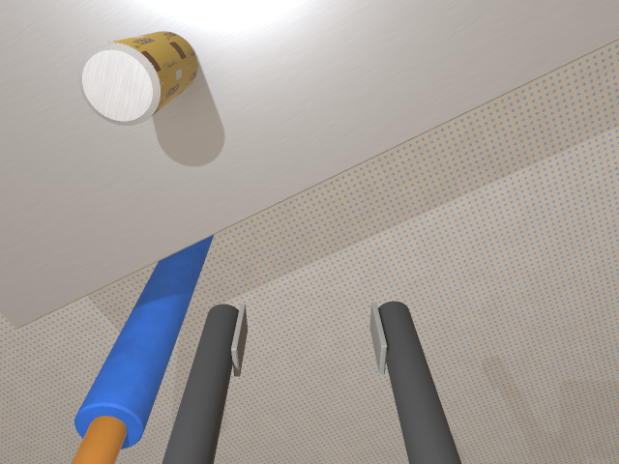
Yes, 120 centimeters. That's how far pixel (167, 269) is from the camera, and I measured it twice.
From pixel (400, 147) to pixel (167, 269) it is 93 centimeters.
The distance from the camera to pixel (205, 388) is 19 centimeters.
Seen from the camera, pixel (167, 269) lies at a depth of 120 centimeters.
